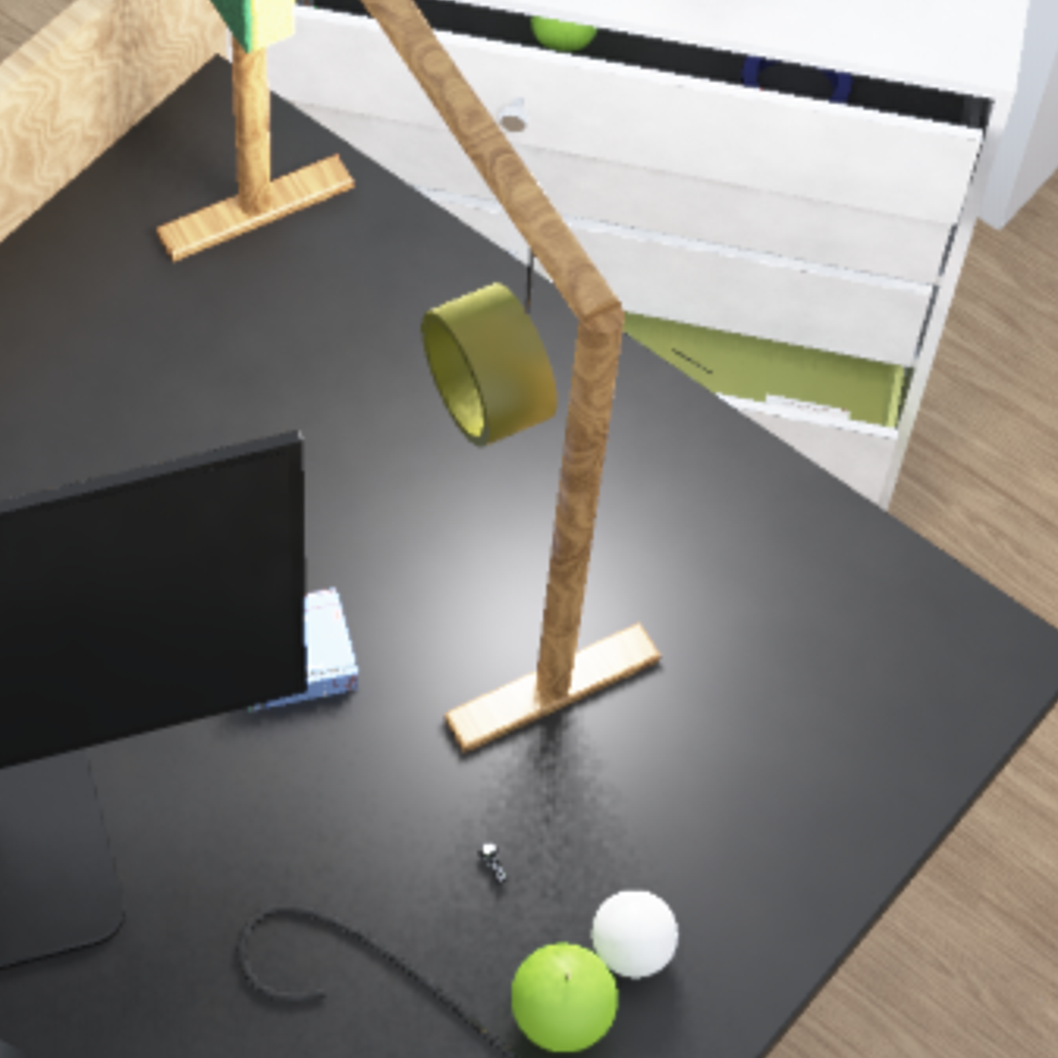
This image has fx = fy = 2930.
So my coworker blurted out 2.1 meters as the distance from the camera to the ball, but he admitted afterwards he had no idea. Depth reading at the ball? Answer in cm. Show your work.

Physical span ~ 5.4 cm
Endpoints: (594, 933), (676, 933)
Apparent span = 676 - 594 = 82 px
Depth = focal length * physical span / apparent span = 2930 * 5.4 / 82 = 193.0 cm
